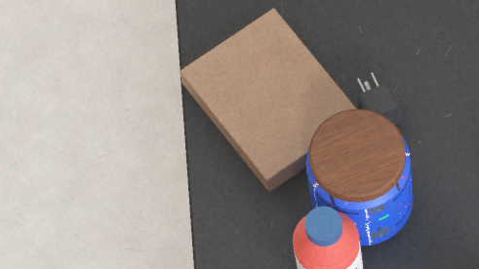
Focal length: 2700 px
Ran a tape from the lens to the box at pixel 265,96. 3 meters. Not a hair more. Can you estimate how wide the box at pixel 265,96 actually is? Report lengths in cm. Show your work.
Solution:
Distance from the camera = 300.0 cm (as stated)
Opposite edges: (223, 134), (316, 59)
Span in pixels = sqrt((316 - 223)^2 + (134 - 59)^2) = 119 px
Real span = distance from the camera * span in pixels / focal length = 300.0 * 119 / 2700 = 13.2 cm
